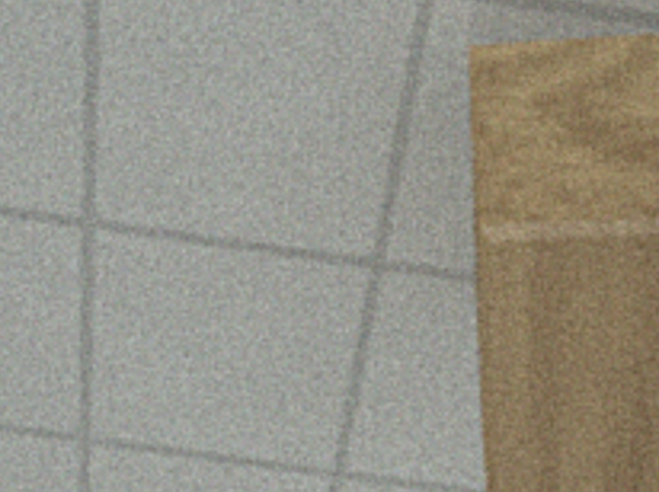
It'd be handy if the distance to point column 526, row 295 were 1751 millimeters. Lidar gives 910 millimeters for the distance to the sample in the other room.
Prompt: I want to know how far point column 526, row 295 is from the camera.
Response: 147 millimeters

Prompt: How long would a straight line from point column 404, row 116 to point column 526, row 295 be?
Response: 53 millimeters

